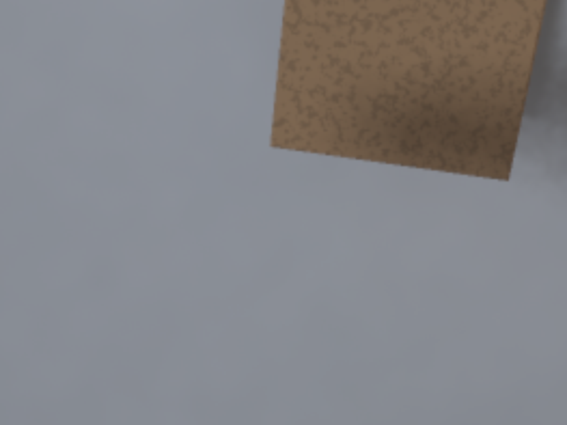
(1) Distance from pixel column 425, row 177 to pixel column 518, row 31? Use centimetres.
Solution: around 8.7 cm
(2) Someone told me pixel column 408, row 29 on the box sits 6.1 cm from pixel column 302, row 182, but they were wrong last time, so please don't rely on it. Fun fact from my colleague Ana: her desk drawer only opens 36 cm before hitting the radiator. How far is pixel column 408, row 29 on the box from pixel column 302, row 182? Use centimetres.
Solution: around 9.2 cm
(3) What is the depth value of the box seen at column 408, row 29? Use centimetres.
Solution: around 25.7 cm
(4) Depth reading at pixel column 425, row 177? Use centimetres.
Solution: around 33.3 cm
